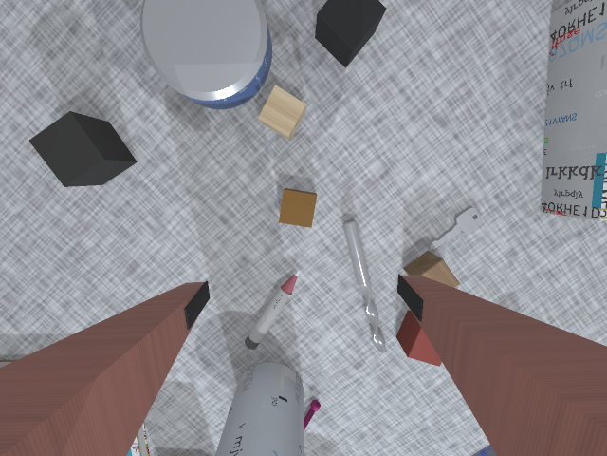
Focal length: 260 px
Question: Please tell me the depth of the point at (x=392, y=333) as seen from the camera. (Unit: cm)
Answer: 25.5 cm

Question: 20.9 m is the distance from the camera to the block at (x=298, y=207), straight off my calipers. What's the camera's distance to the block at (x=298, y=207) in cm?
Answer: It looks closer to 20.9 cm, so I'd double-check that 20.9 m.

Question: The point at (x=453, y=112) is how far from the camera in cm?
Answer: 21.5 cm

